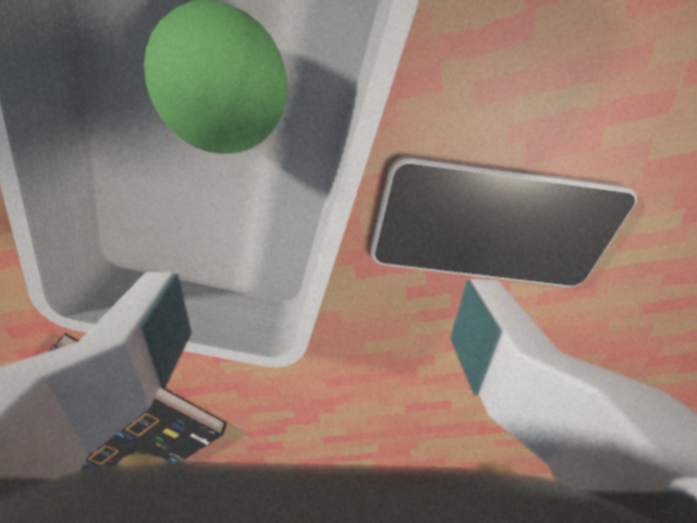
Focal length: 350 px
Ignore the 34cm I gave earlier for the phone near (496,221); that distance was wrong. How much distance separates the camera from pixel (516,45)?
Roughly 17cm.
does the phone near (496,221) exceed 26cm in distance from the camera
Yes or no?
No.
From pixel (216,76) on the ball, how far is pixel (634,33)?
Roughly 19cm.
